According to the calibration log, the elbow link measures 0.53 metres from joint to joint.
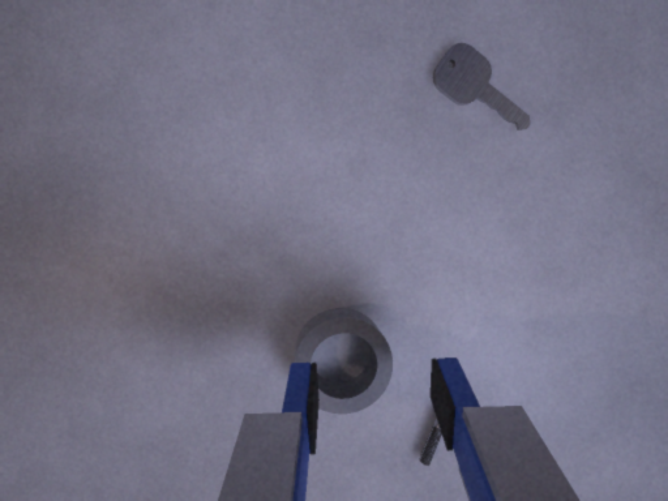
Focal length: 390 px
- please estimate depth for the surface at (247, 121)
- Roughly 0.19 metres from the viewpoint.
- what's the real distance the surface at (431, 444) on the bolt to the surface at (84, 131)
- I get 0.231 metres.
